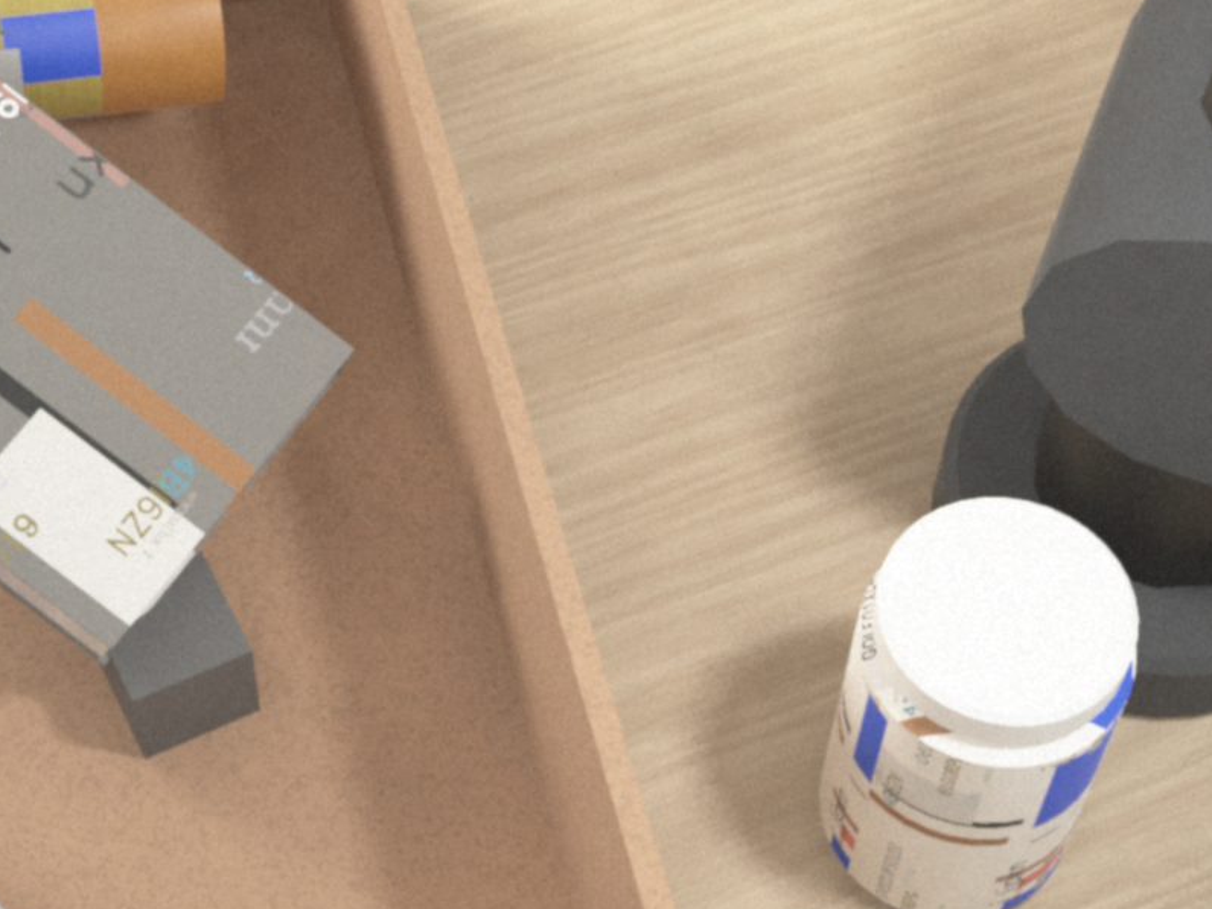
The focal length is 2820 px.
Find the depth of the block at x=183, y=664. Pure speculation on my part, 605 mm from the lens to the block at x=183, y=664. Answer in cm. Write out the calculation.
Actual span ≈ 4.1 cm
Opposite edges: (112, 686), (240, 626)
Apparent span = √((240 − 112)² + (686 − 626)²) = 141 px
Depth = focal length × actual span / apparent span = 2820 × 4.1 / 141 = 82.0 cm
